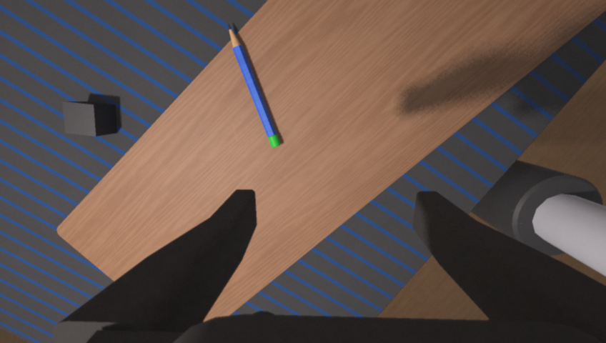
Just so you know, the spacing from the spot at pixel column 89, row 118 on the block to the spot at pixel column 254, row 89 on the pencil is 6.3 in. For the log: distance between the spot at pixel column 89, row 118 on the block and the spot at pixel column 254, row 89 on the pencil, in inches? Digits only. 6.3
